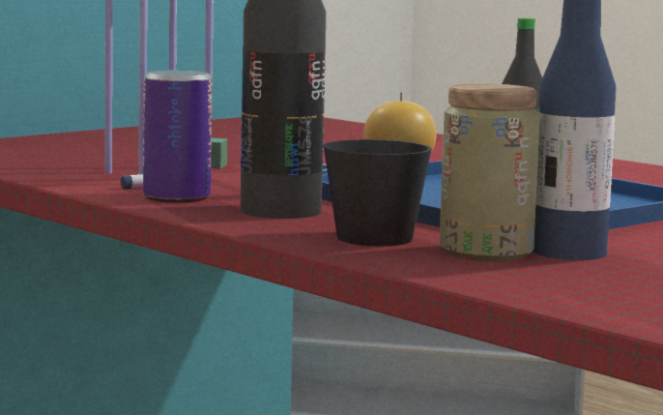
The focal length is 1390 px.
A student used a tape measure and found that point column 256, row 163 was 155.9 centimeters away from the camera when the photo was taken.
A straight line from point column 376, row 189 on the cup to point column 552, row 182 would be 17.4 centimeters long.
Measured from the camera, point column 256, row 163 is 155.9 centimeters away.
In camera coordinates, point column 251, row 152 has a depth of 156.2 centimeters.
